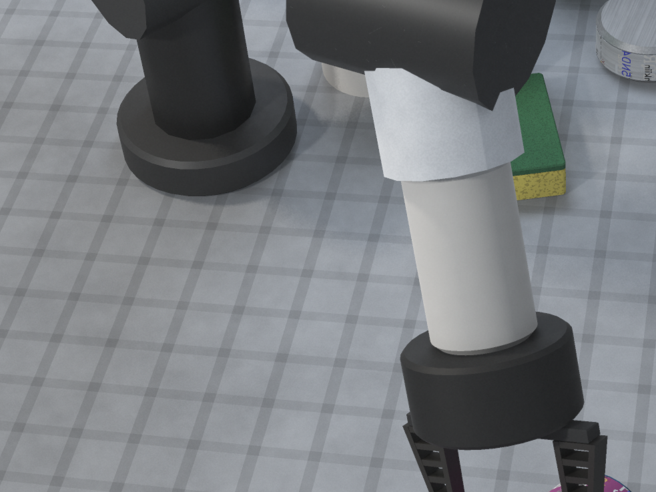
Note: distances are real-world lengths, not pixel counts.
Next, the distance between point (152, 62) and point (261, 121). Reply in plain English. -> The segment joining point (152, 62) and point (261, 121) has a length of 10 cm.
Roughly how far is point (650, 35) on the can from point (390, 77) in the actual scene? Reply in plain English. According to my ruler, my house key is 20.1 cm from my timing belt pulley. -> The Euclidean distance from point (650, 35) on the can to point (390, 77) measures 72.2 cm.
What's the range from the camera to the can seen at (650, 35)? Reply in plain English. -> In camera coordinates, the can seen at (650, 35) has a depth of 137.2 cm.
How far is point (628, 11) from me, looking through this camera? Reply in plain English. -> The camera is separated from point (628, 11) by 139.6 cm.
